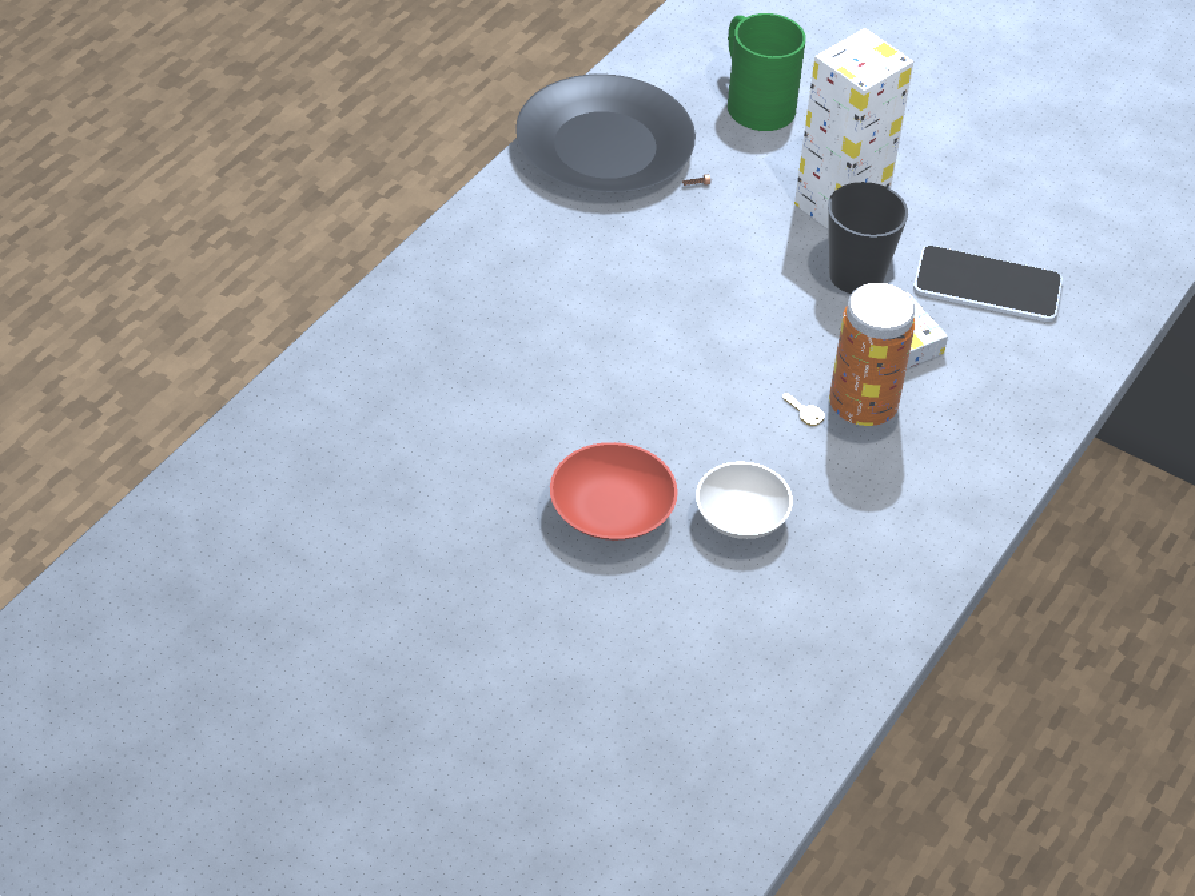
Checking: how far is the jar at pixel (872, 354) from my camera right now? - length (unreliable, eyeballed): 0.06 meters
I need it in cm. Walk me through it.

Actual size ≈ 14.5 cm
Edge pixels: (858, 423), (886, 283)
Size in the image = √((886 − 858)² + (423 − 283)²) = 143 px
Focal length ≈ 2260 px
Distance from the camera = focal length × actual size / size in the image = 2260 × 14.5 / 143 = 229.2 cm
